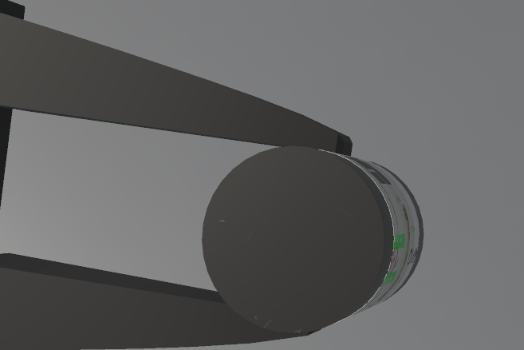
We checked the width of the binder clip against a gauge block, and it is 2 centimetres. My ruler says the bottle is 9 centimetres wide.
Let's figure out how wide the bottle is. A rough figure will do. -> 9 centimetres
